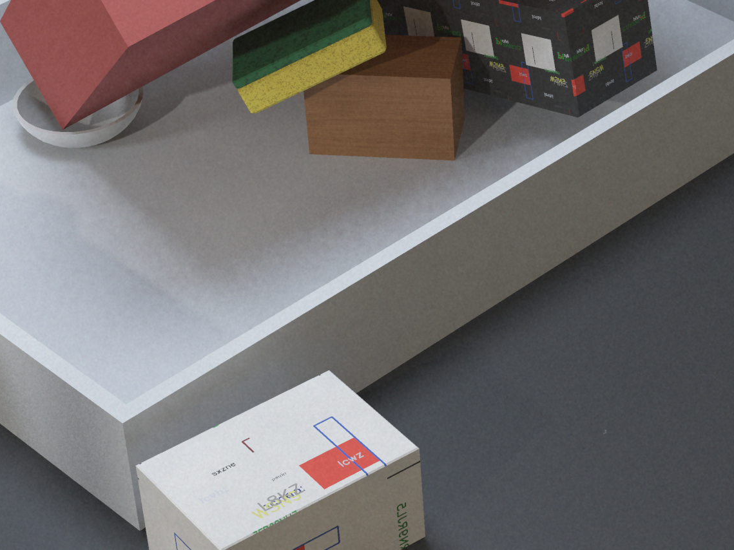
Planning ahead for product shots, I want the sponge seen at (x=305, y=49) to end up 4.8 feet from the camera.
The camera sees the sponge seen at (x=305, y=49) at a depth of 5 feet.
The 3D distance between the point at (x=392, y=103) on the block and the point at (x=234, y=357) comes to 1 foot.
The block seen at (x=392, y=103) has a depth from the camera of 5.1 feet.
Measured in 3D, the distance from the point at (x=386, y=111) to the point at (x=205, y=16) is 0.6 feet.
